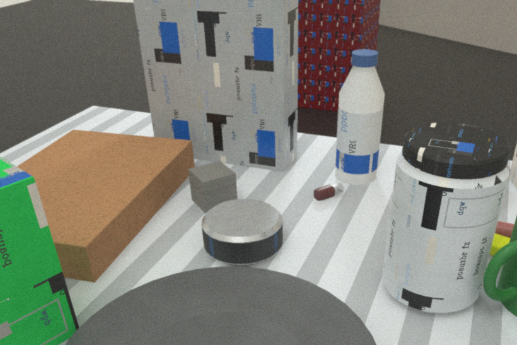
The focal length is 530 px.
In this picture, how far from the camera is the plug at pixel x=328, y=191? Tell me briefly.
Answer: Its depth is about 64 cm.
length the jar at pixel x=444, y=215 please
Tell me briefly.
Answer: It comes to about 16.4 cm.
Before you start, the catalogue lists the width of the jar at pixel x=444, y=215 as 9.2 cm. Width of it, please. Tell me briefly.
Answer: 9.2 cm
